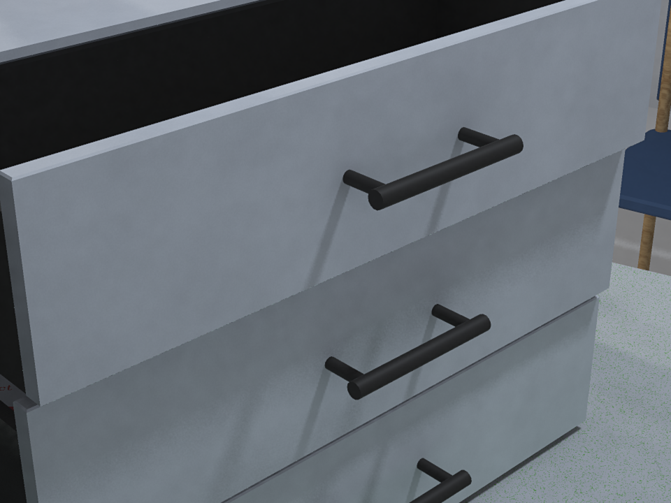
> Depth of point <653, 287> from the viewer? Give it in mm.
Approximately 1159 millimetres.
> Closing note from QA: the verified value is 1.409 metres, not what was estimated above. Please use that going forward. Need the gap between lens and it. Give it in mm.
1409 millimetres.
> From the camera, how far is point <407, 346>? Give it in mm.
Approximately 907 millimetres.
